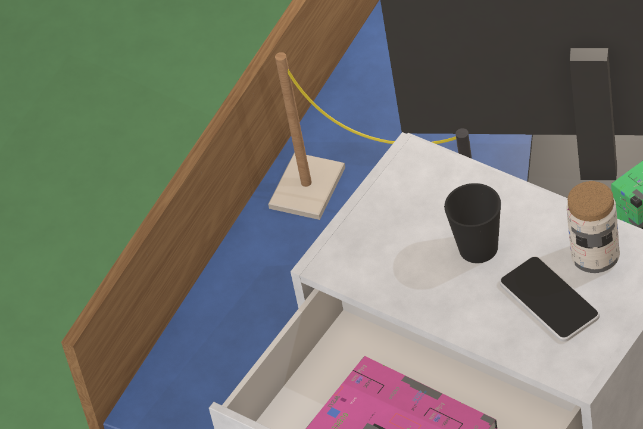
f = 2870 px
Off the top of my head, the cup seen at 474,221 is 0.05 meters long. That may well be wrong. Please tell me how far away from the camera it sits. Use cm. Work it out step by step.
Real size ≈ 11.1 cm
Edges: (472, 183), (472, 262)
Apparent size = 262 - 183 = 79 px
Distance from the camera = focal length · real size / apparent size = 2870 · 11.1 / 79 = 403.3 cm
